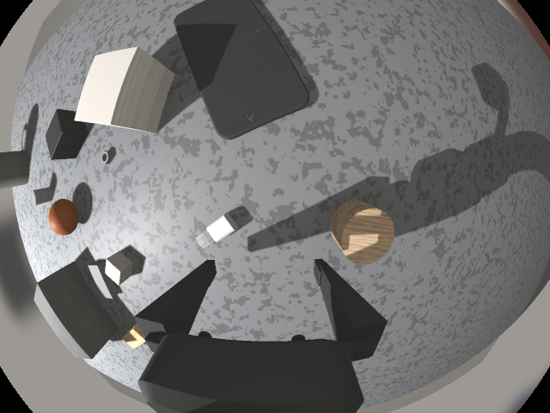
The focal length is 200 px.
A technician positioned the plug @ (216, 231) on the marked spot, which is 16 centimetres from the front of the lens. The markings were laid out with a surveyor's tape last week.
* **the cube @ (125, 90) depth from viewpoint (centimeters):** 9.6
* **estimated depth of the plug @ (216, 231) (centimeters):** 16
